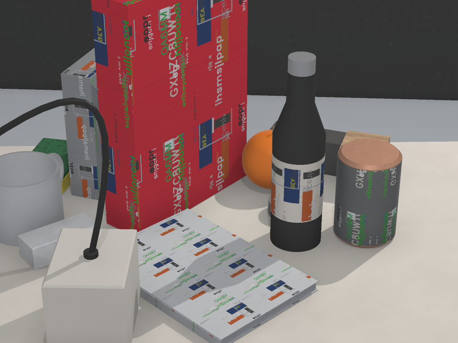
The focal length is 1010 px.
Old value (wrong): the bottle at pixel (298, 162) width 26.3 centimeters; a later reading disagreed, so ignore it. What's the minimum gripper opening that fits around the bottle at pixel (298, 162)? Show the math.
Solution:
Depth: about 112.7 cm
Edges: (272, 150), (324, 152)
Span in pixels = sqrt((324 - 272)^2 + (152 - 150)^2) = 52 px
Actual span = depth * span in pixels / focal length = 112.7 * 52 / 1010 = 5.8 cm
